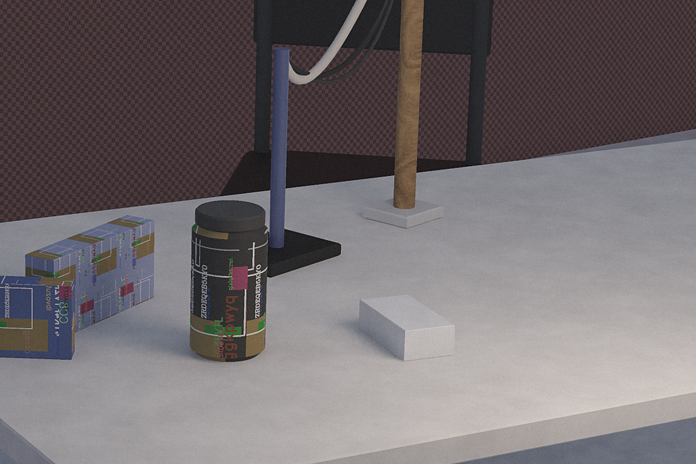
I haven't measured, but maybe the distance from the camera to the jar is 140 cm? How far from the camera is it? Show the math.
Physical size ~ 7.4 cm
Edges: (191, 280), (266, 281)
Apparent size = sqrt((266 - 191)**2 + (281 - 280)**2) = 75 px
Focal length ~ 2410 px
Distance = focal length * physical size / apparent size = 2410 * 7.4 / 75 = 237.8 cm
